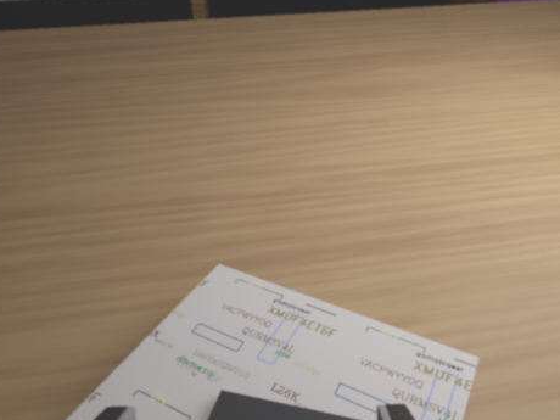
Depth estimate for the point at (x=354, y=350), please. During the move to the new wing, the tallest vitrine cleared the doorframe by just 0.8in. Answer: 8.9in.
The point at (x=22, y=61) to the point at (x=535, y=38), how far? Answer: 31in.
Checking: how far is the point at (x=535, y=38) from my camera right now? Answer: 28.5in.
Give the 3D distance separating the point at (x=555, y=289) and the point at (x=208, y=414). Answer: 9.1in.
